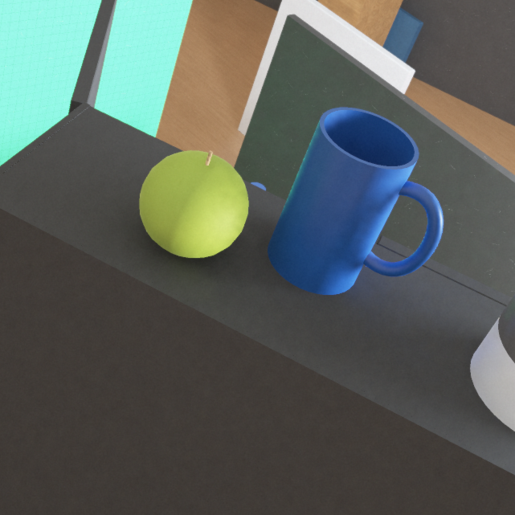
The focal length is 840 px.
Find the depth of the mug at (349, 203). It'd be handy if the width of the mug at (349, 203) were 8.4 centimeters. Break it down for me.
True span ≈ 10.0 cm
Endpoints: (294, 183), (438, 242)
Span in pixels = sqrt((438 - 294)^2 + (242 - 183)^2) = 156 px
Distance from the camera = focal length * true span / span in pixels = 840 * 10.0 / 156 = 53.8 cm
